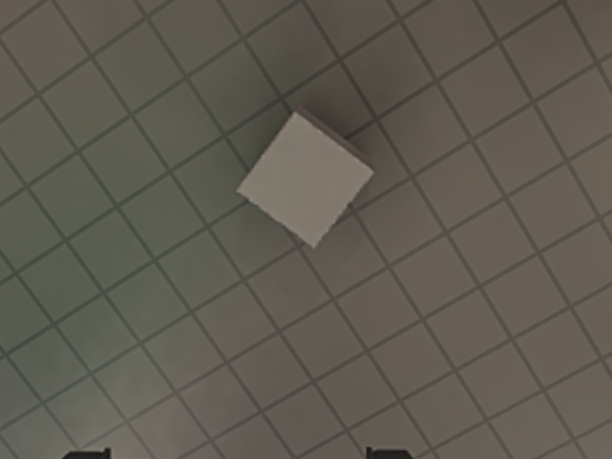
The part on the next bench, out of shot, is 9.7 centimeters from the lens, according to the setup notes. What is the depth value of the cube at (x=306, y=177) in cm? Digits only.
25.2
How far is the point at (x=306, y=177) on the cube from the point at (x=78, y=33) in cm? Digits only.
10.4
